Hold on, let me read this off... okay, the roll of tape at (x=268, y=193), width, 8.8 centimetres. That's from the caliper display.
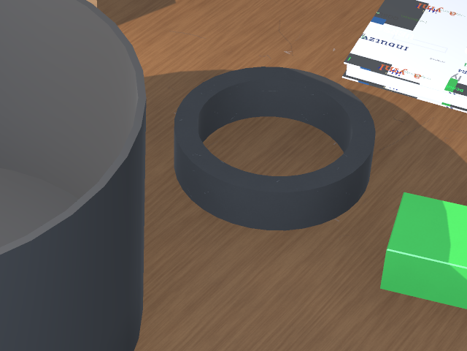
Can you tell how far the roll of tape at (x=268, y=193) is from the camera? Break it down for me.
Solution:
True size ≈ 8.8 cm (as stated)
Edge pixels: (174, 148), (373, 148)
Size in the image = 373 - 174 = 199 px
Focal length ≈ 1200 px
Distance from the camera = focal length * true size / size in the image = 1200 * 8.8 / 199 = 53.1 cm
